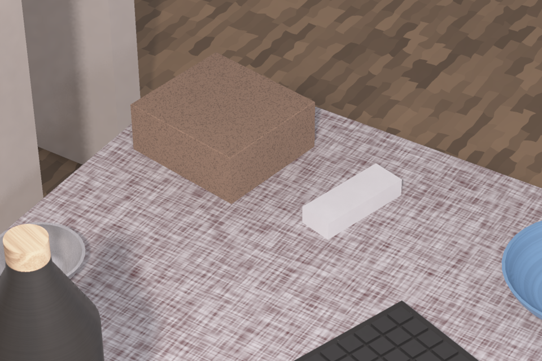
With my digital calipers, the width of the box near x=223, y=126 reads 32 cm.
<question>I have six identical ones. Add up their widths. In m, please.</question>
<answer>1.92 m.</answer>
